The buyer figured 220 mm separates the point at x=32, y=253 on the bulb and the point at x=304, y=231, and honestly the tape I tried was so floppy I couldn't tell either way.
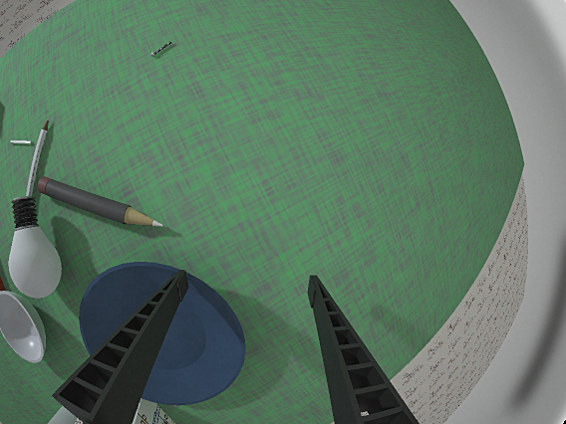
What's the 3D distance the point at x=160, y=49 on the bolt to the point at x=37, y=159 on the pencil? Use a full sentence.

A straight line from the point at x=160, y=49 on the bolt to the point at x=37, y=159 on the pencil would be 160 mm long.

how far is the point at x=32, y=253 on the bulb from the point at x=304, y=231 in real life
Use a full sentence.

Measured in 3D, the distance from the point at x=32, y=253 on the bulb to the point at x=304, y=231 is 231 mm.

